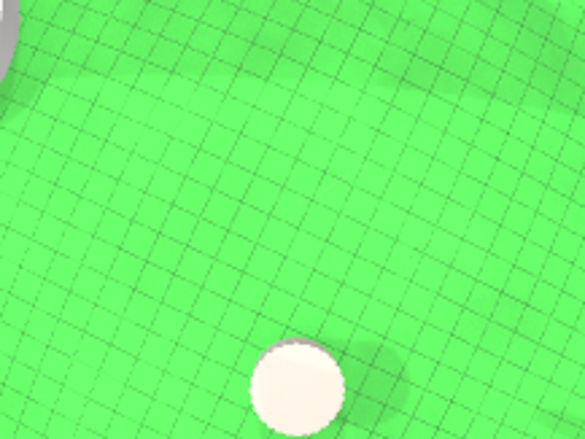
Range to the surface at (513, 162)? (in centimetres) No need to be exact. 23cm
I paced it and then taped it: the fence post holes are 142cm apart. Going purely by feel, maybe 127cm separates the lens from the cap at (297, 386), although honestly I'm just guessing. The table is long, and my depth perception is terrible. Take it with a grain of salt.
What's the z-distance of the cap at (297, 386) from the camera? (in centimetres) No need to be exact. 20cm
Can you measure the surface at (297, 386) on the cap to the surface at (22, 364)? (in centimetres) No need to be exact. 11cm
